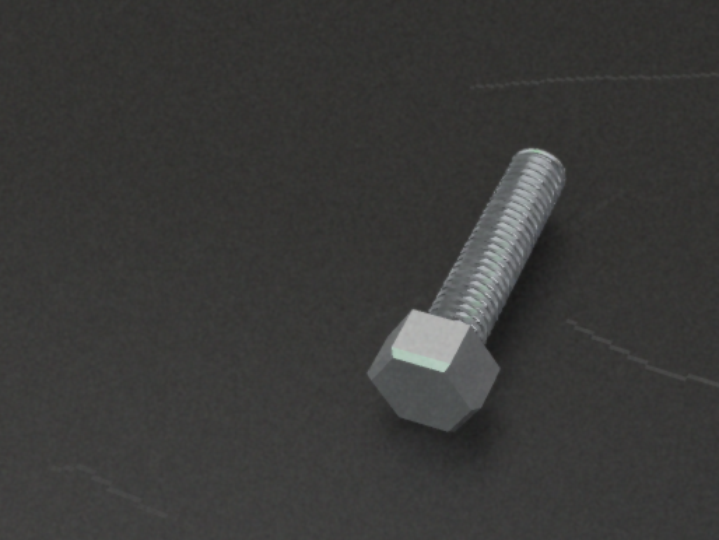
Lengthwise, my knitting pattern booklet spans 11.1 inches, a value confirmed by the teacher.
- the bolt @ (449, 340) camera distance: 7.2 inches
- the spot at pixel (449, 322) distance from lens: 7.2 inches
